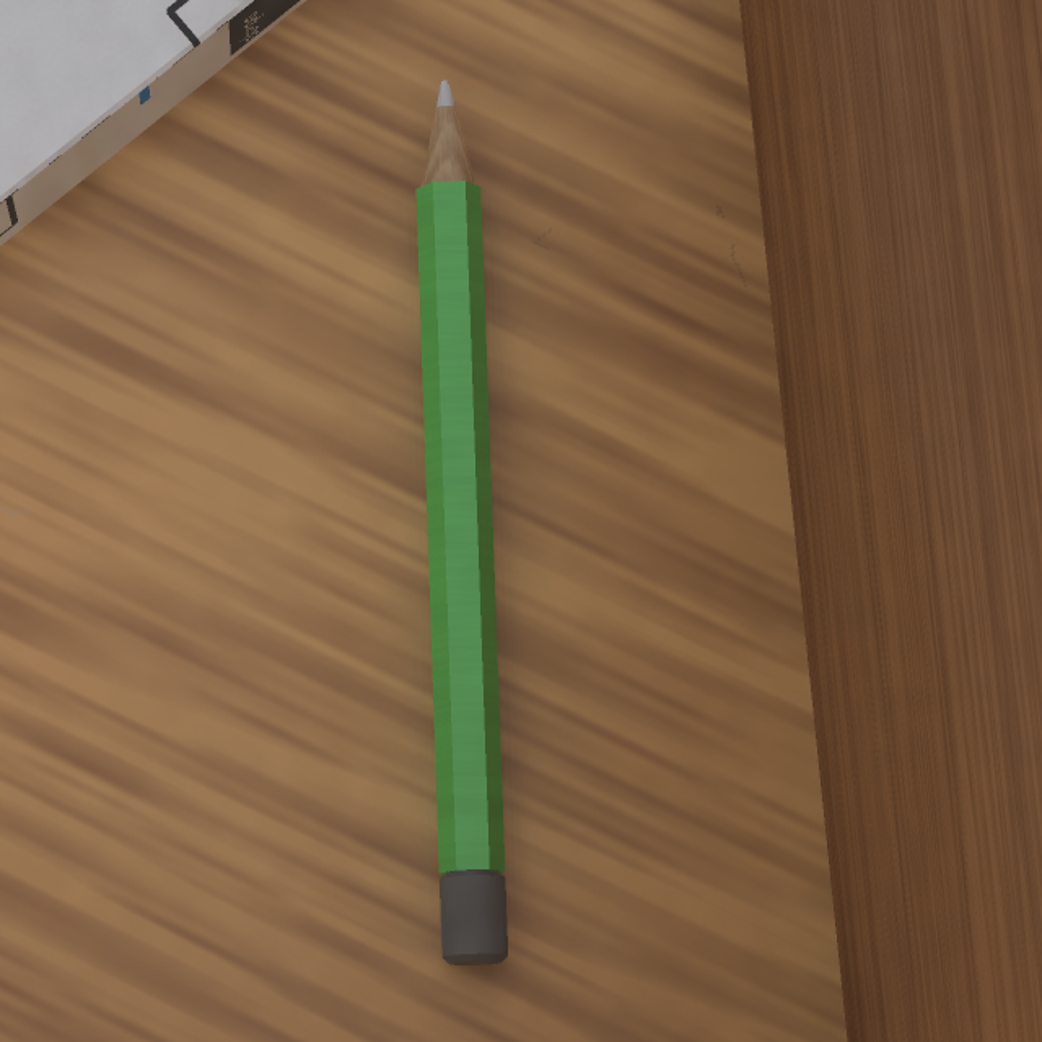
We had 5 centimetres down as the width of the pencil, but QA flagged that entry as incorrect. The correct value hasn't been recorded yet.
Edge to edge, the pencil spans 1 centimetre.
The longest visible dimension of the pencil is 14 centimetres.
